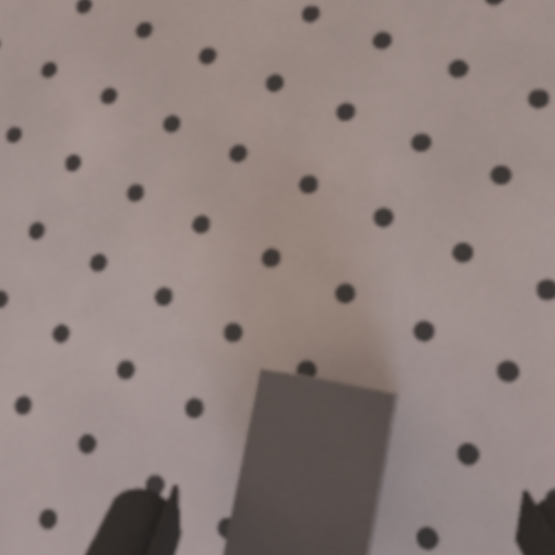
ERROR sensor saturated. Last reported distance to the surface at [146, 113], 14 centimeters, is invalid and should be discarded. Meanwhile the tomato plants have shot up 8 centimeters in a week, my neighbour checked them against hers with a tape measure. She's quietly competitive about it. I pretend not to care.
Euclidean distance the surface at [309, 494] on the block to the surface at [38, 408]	10 centimeters
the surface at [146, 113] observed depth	19 centimeters
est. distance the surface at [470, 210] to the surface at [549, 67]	5 centimeters
